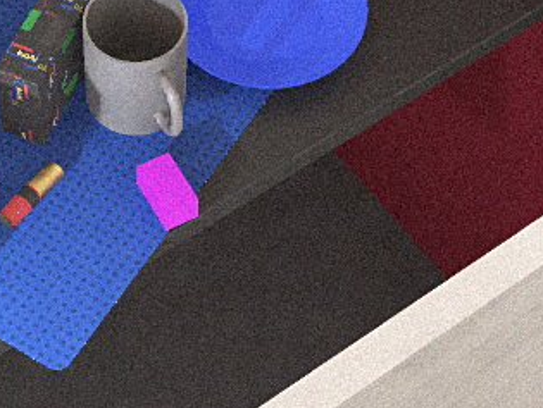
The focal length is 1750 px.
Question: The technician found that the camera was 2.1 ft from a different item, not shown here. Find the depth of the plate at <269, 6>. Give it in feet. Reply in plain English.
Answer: The depth is 5.2 ft.

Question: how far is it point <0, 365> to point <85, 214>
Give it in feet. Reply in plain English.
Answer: About 3.1 ft, straight-line.

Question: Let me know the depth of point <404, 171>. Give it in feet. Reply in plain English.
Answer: Estimated at 7.9 ft.

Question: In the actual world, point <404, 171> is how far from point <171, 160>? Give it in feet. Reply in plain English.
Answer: Close to 3.2 ft.

